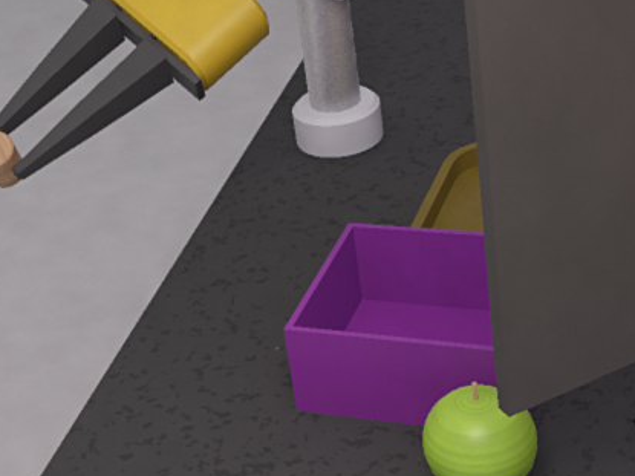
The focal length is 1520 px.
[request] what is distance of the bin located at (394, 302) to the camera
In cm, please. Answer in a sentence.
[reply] The camera is separated from the bin located at (394, 302) by 98.9 centimetres.
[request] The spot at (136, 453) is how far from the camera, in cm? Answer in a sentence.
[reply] The camera sees the spot at (136, 453) at a depth of 88.9 centimetres.
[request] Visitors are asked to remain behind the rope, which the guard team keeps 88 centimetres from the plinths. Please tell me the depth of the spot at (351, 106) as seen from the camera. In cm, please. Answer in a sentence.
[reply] Along the camera's viewing axis, the spot at (351, 106) is 116.8 centimetres out.
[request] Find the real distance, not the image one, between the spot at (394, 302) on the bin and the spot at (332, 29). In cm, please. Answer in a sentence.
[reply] Taking depth into account, the spot at (394, 302) on the bin and the spot at (332, 29) are 24.6 centimetres apart.
